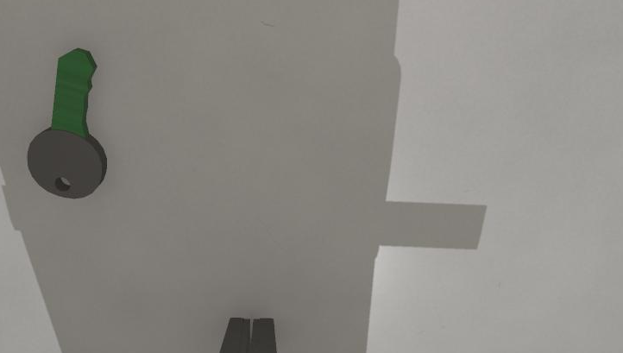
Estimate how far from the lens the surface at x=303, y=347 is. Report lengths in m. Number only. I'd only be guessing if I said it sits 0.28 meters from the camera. 0.153
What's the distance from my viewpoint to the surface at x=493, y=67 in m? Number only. 0.118
